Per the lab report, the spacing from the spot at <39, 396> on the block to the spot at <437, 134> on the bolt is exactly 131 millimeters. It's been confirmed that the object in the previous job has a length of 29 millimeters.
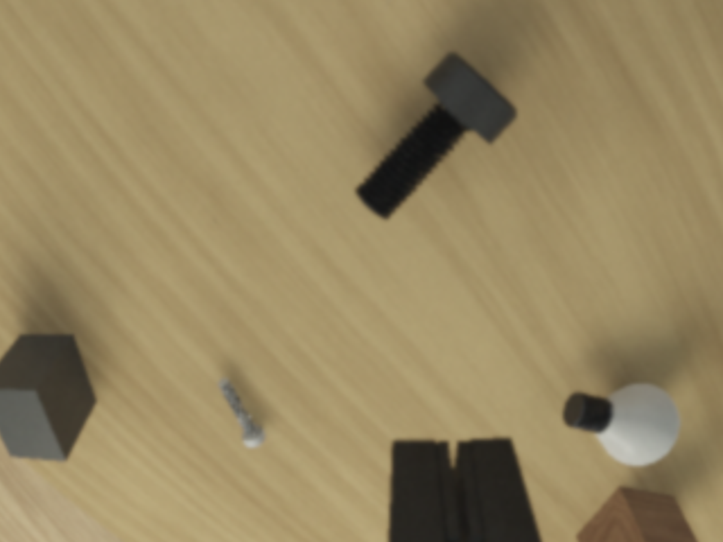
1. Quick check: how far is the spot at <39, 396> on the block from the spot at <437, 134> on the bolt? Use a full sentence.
Taking depth into account, the spot at <39, 396> on the block and the spot at <437, 134> on the bolt are 131 millimeters apart.
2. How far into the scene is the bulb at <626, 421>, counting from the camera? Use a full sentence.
The z-distance from the camera to the bulb at <626, 421> is 177 millimeters.
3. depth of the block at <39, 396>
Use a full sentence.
Along the camera's viewing axis, the block at <39, 396> is 159 millimeters out.
